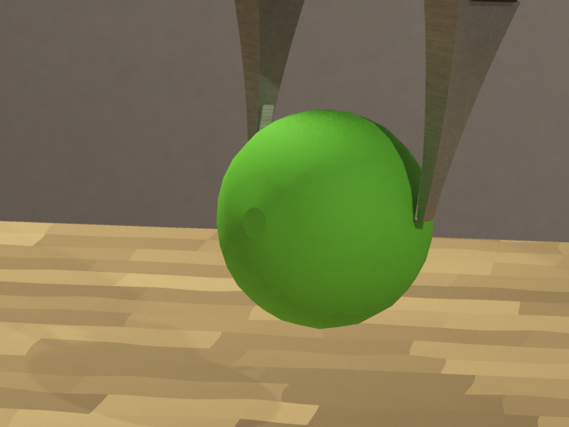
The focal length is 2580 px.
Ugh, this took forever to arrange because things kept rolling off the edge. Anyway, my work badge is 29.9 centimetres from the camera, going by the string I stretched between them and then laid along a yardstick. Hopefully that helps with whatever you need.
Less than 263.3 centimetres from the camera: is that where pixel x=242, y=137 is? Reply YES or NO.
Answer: NO
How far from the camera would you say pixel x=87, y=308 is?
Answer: Around 116.1 centimetres
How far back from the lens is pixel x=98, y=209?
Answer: Around 389.2 centimetres
